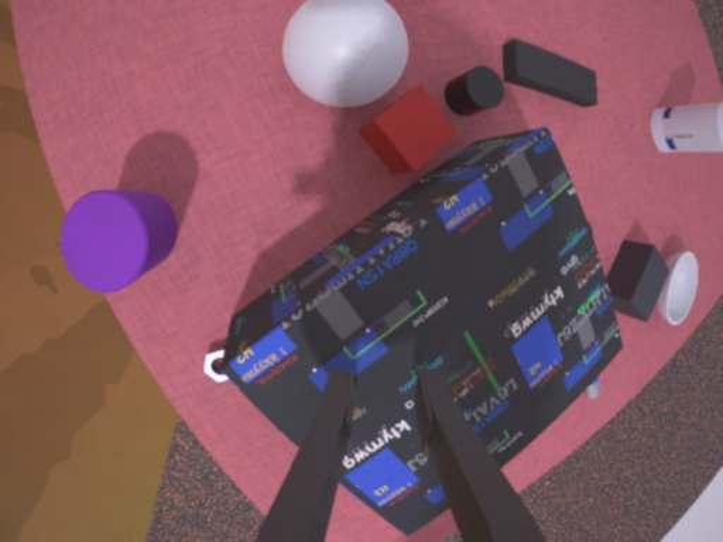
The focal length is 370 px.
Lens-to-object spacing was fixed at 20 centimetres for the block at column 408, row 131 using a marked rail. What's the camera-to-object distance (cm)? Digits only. 20
